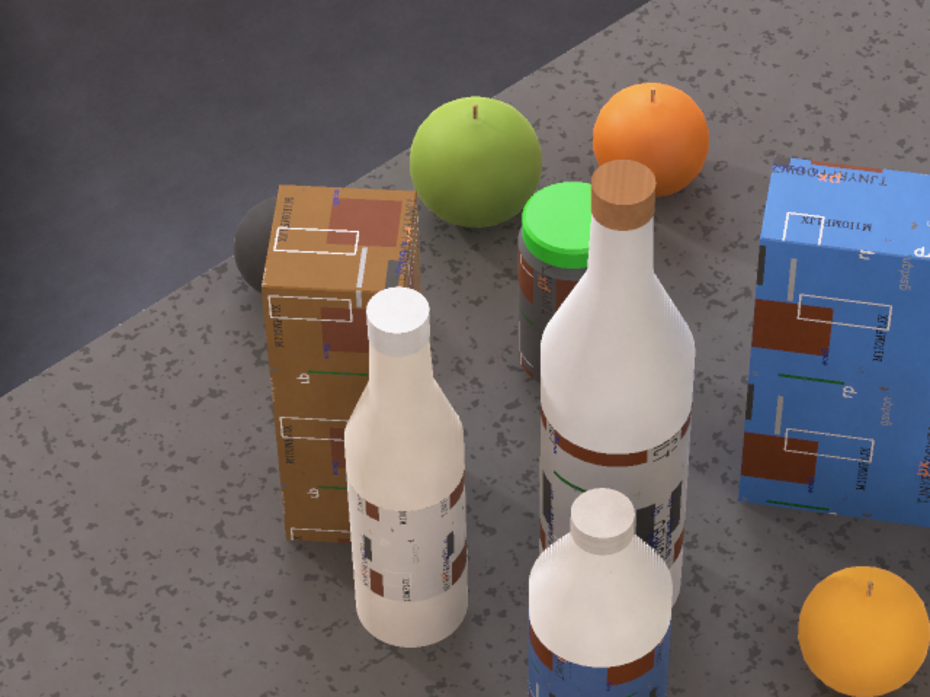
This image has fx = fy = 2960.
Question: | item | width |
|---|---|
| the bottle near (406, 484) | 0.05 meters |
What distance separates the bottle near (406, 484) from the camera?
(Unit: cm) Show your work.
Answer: True size ≈ 5.0 cm (your figure)
Endpoints: (346, 470), (463, 464)
Size in pixels = √((463 - 346)² + (470 - 464)²) = 117 px
Distance = focal length · true size / size in pixels = 2960 · 5.0 / 117 = 126.5 cm
